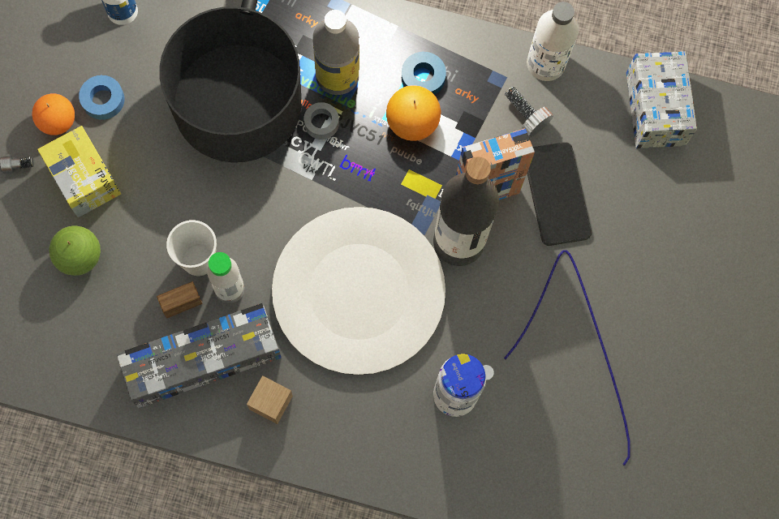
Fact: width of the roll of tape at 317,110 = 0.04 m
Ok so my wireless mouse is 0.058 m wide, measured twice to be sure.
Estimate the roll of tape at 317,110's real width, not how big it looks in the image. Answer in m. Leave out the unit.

0.04

